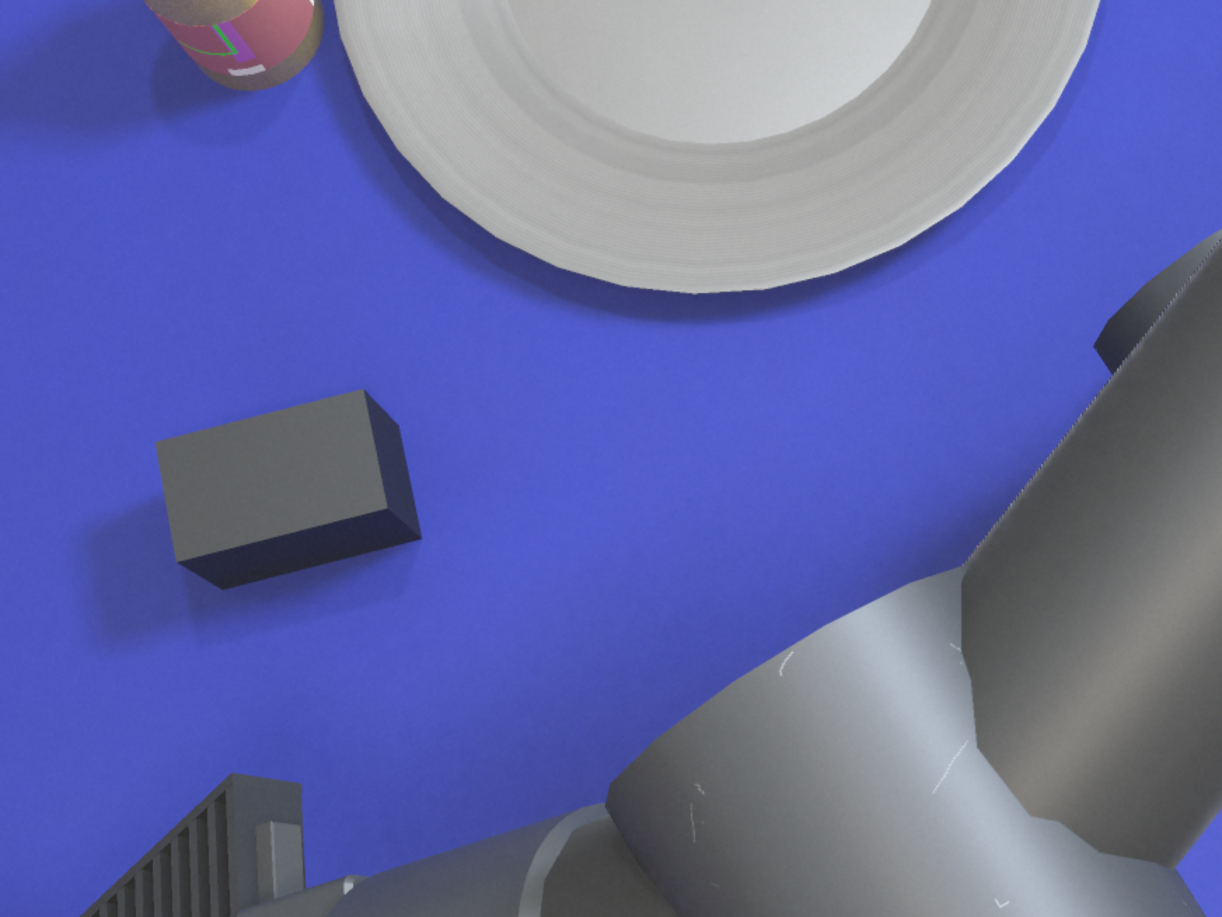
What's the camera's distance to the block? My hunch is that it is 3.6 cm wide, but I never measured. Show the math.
Physical size ≈ 7.7 cm
Endpoints: (170, 520), (405, 460)
Size in the image = √((405 − 170)² + (520 − 460)²) = 243 px
Focal length ≈ 2680 px
Distance = focal length × physical size ÷ size in the image = 2680 × 7.7 ÷ 243 = 84.9 cm
